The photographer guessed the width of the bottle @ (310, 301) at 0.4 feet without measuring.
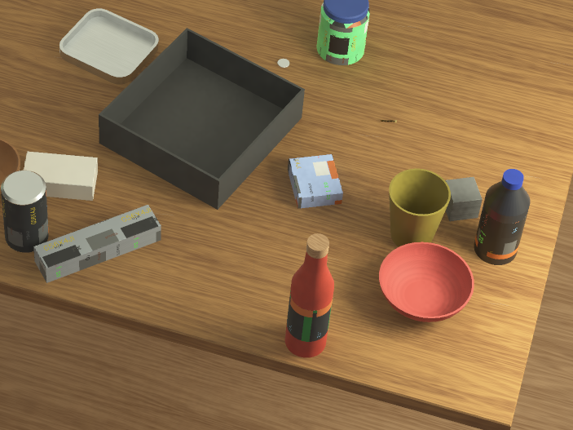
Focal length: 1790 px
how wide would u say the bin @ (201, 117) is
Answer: 0.8 feet or so.
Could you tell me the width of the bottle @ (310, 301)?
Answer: Roughly 0.2 feet.
